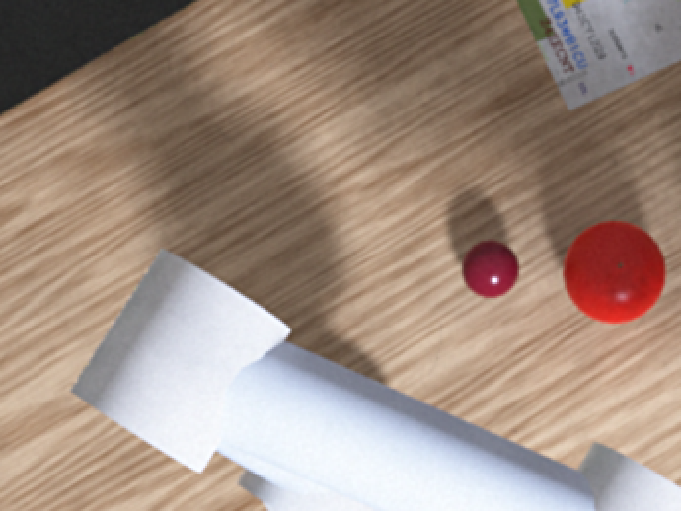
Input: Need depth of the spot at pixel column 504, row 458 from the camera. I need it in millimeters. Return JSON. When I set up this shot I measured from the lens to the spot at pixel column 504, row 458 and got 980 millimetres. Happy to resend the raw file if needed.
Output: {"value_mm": 980}
